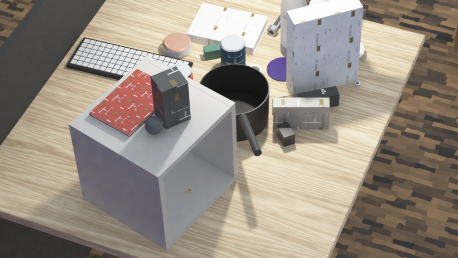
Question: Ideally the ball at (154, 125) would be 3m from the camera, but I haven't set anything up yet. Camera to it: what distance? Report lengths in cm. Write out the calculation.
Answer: Physical size ~ 4.6 cm
Edges: (147, 131), (160, 118)
Apparent size = sqrt((160 - 147)**2 + (131 - 118)**2) = 18 px
Focal length ~ 1140 px
Depth = focal length * physical size / apparent size = 1140 * 4.6 / 18 = 291.3 cm
